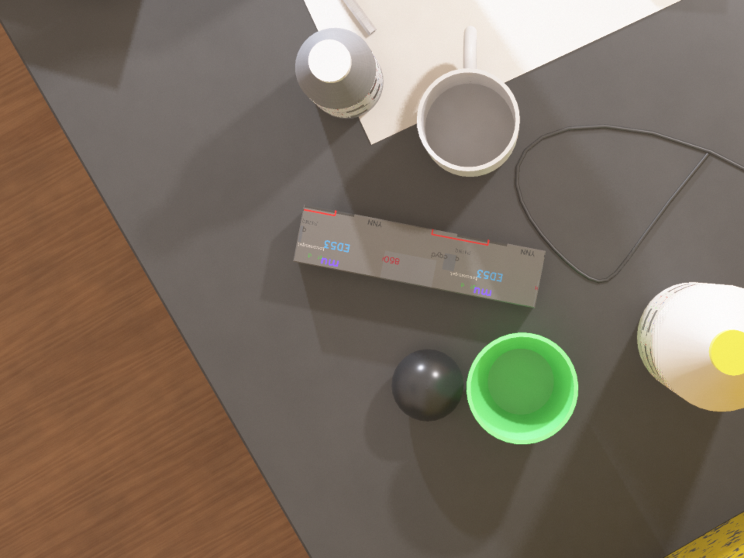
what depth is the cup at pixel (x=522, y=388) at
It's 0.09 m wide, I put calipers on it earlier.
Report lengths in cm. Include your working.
Actual size ~ 9.0 cm, as given
Edge pixels: (469, 406), (575, 370)
Size in the image = sqrt((575 - 469)**2 + (406 - 370)**2) = 112 px
Focal length ~ 2230 px
Distance from the camera = focal length * actual size / size in the image = 2230 * 9.0 / 112 = 179.2 cm
